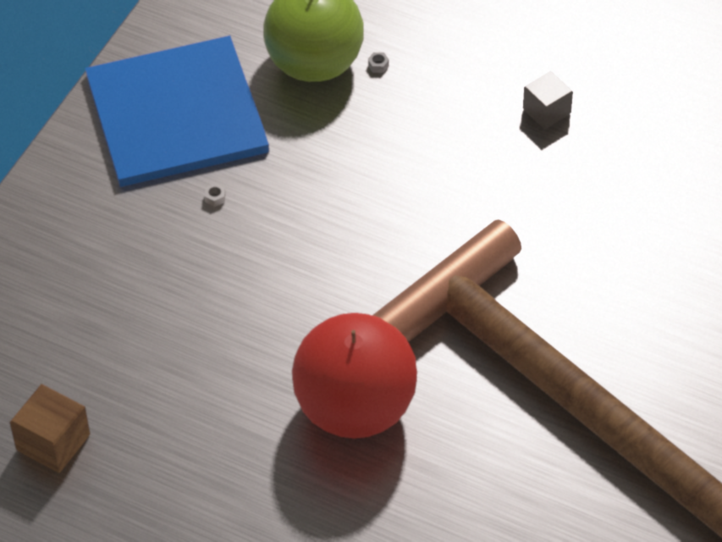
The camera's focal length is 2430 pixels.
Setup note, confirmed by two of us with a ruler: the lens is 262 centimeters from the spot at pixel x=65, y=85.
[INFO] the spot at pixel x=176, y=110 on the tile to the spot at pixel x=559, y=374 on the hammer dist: 33 centimeters
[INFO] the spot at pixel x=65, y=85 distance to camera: 262 centimeters
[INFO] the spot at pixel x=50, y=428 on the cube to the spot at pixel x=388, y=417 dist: 20 centimeters
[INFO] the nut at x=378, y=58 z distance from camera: 164 centimeters
